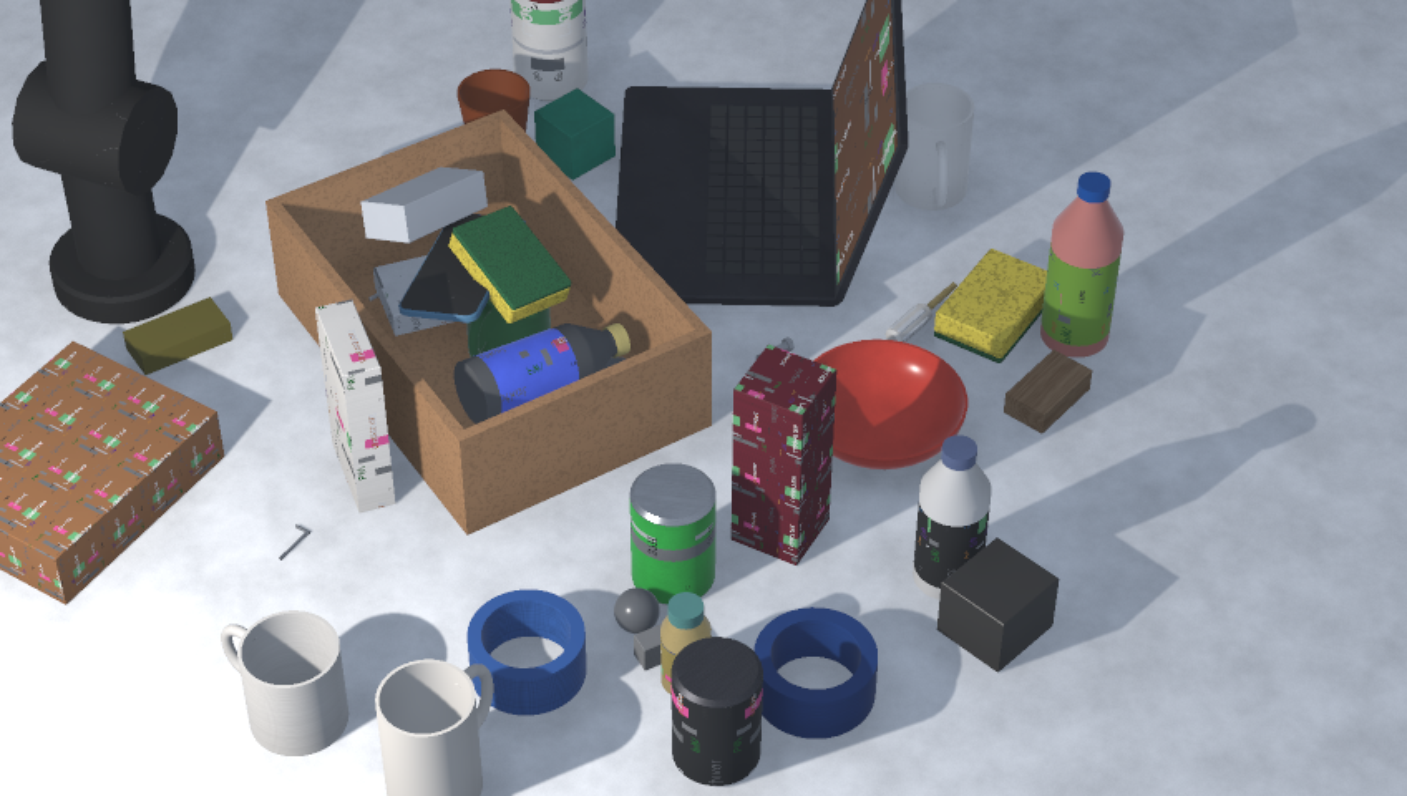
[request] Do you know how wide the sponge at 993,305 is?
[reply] 8 centimetres
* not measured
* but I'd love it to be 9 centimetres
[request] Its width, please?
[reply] 8 centimetres
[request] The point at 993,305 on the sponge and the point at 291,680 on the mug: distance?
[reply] 77 centimetres
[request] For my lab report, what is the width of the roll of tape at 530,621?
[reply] 10 centimetres
